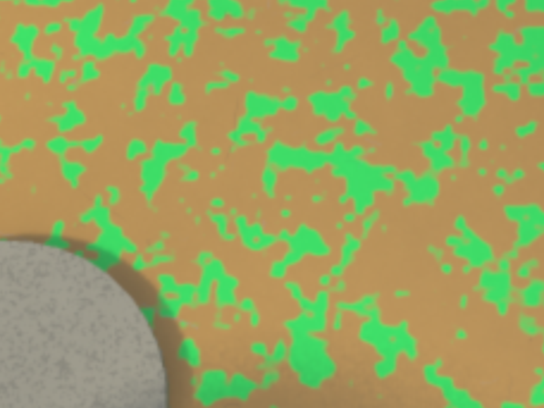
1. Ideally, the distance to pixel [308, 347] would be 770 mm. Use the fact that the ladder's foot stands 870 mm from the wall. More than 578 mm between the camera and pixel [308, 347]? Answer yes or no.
No
